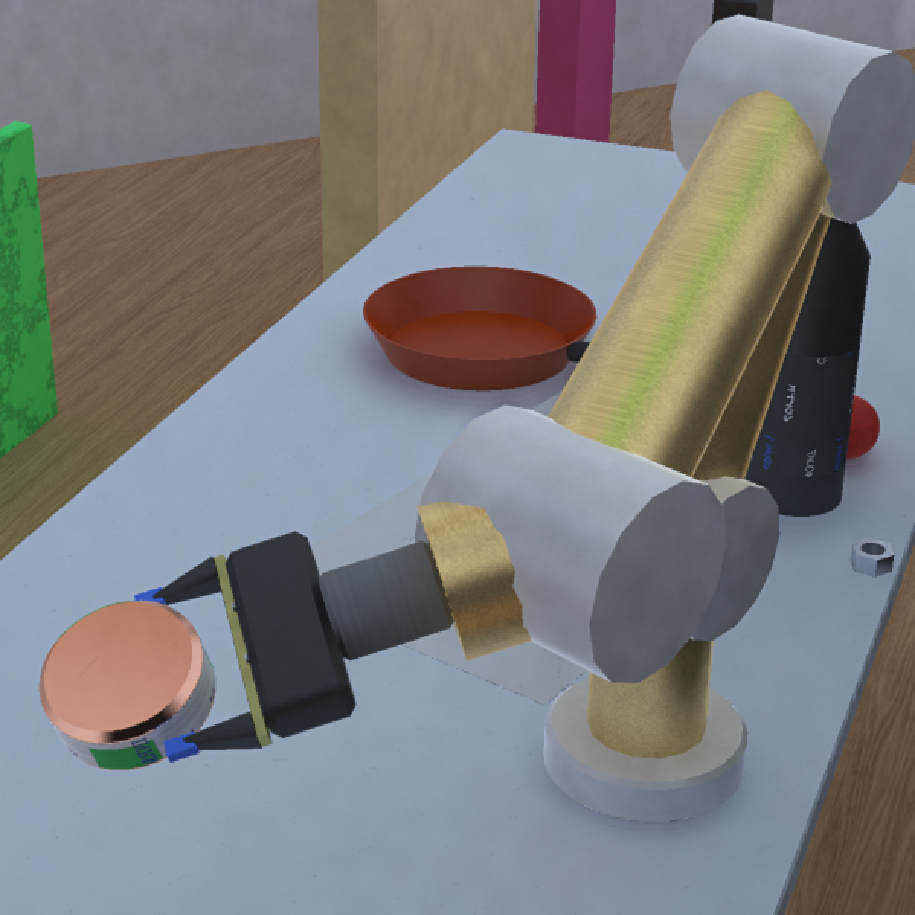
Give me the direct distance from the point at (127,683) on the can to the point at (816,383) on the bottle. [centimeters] It comes to 85cm.
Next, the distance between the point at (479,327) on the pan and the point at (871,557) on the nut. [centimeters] They're about 58.7cm apart.
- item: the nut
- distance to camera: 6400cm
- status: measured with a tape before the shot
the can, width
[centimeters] About 8.3cm across.
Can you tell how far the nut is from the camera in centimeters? Roughly 163.7cm. The 6400cm figure must have the wrong number or unit.
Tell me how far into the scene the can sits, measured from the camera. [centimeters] It's 98cm away.
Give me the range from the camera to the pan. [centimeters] Roughly 207.4cm.
